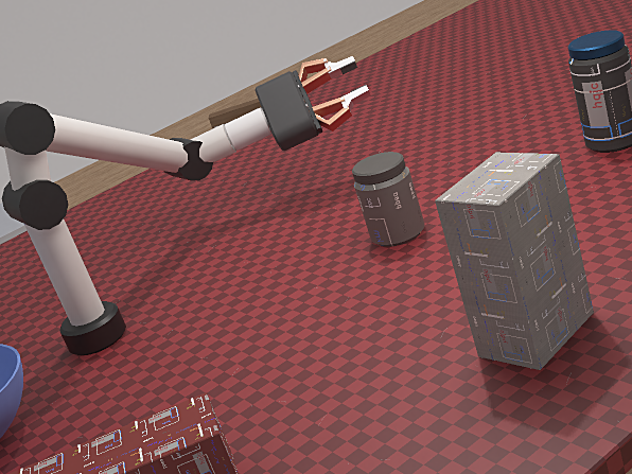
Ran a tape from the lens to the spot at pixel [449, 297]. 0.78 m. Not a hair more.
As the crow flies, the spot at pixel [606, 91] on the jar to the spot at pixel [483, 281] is 0.35 m.
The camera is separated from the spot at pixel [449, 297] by 0.78 m.
